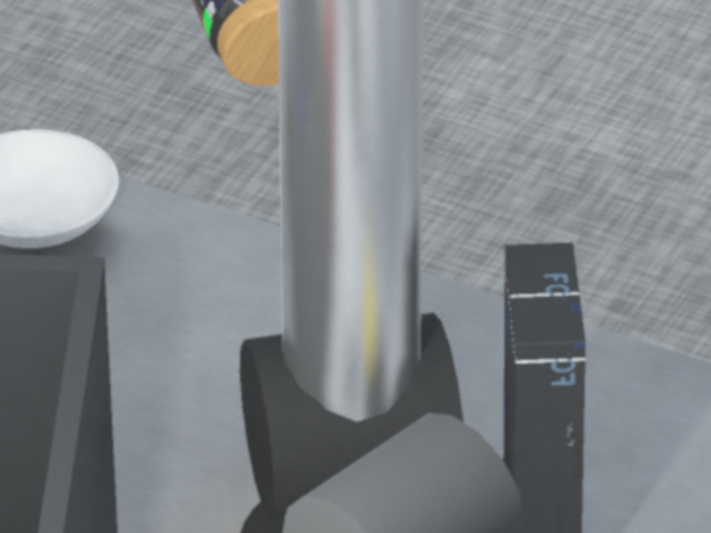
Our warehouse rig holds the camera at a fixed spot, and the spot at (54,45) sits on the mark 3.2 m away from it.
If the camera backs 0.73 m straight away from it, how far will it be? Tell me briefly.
It works out to 3.93 m.
